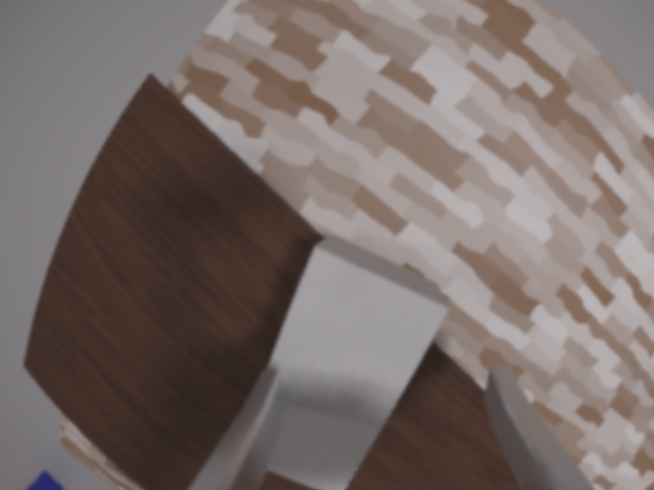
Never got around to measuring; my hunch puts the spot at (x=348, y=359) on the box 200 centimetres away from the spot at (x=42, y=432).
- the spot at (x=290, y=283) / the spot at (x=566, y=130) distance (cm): 17.8
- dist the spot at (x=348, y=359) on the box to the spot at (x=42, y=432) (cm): 242
